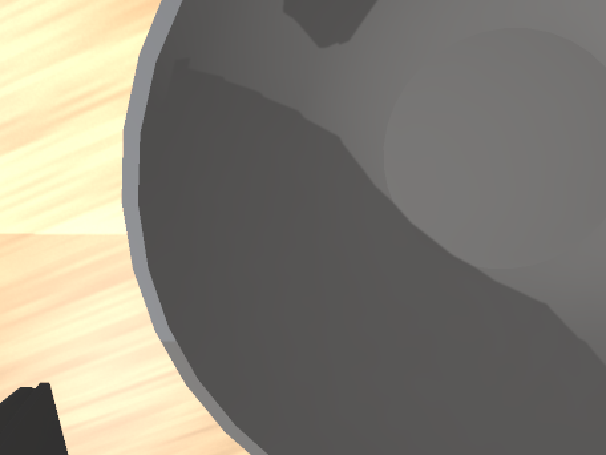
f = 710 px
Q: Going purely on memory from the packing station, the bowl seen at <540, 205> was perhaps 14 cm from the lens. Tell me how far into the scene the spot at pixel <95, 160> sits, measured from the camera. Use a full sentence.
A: The distance from the camera to the spot at pixel <95, 160> is 19.6 cm.
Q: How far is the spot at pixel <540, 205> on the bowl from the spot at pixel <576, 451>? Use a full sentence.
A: As the crow flies, the spot at pixel <540, 205> on the bowl to the spot at pixel <576, 451> is 6.3 cm.
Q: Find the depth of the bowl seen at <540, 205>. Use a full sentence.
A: The bowl seen at <540, 205> is at a depth of 18 cm.
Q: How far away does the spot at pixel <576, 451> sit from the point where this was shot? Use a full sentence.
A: The z-distance from the camera to the spot at pixel <576, 451> is 17 cm.
